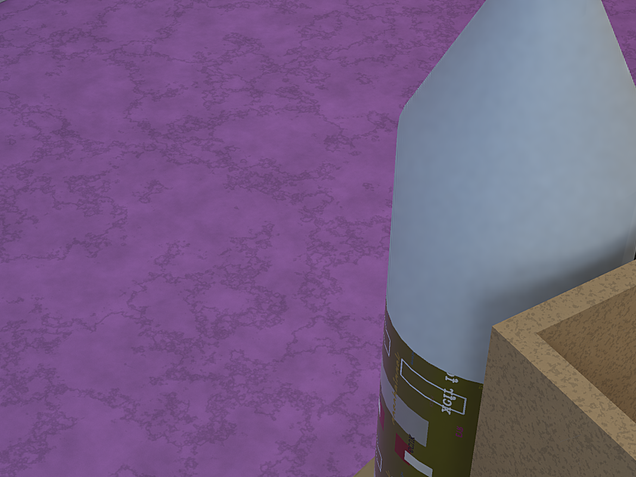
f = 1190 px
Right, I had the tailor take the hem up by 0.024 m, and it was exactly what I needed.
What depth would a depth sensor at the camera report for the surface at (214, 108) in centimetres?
approximately 207.6 cm

